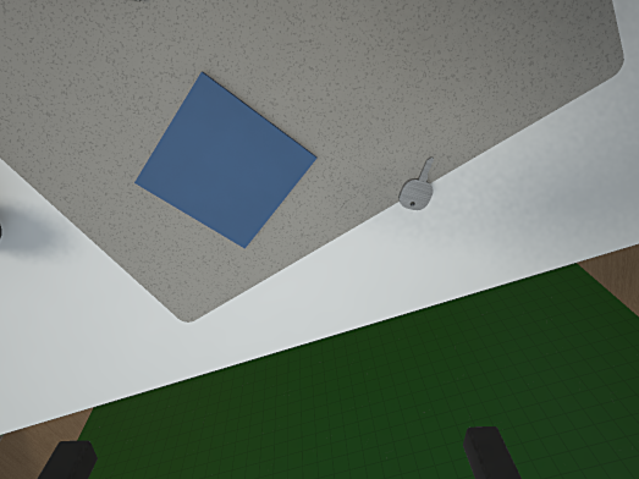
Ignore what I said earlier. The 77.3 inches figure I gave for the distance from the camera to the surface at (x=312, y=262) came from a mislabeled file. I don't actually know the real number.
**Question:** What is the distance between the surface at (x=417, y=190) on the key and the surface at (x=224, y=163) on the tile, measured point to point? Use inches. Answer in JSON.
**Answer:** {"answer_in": 5.8}

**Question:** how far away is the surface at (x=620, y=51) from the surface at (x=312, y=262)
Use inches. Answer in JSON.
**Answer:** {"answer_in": 10.6}

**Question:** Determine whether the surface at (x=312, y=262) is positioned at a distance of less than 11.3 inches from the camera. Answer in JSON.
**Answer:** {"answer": false}

